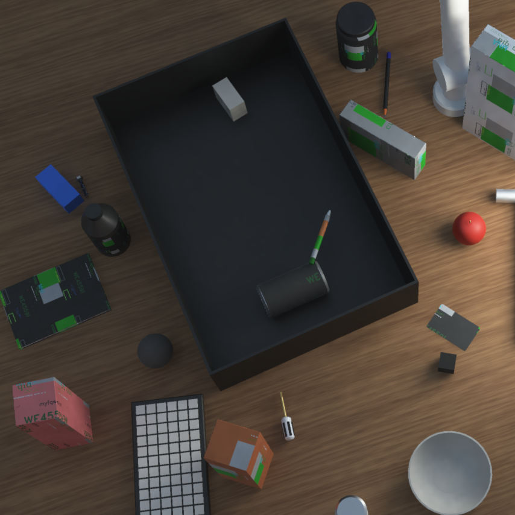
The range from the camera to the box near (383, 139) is 2.1 metres.
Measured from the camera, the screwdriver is 2 metres away.
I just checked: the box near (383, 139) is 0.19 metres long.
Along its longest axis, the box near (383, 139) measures 0.19 metres.
